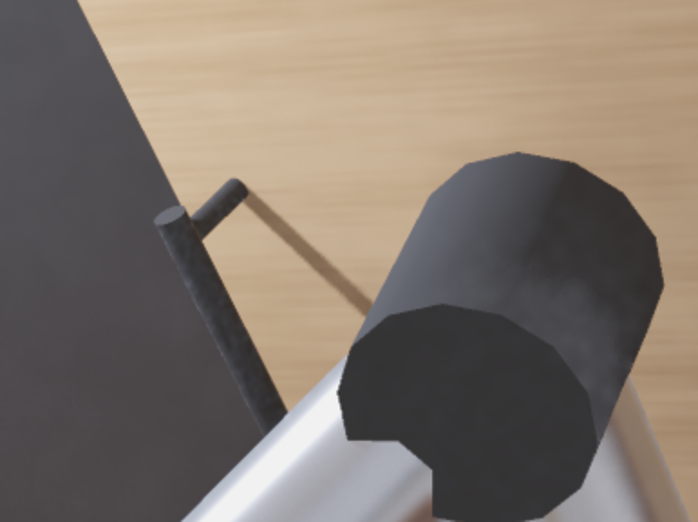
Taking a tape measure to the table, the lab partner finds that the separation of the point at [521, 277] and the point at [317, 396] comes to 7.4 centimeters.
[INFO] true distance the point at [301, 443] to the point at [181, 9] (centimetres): 20.5
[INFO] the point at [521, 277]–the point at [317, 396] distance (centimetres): 7.4
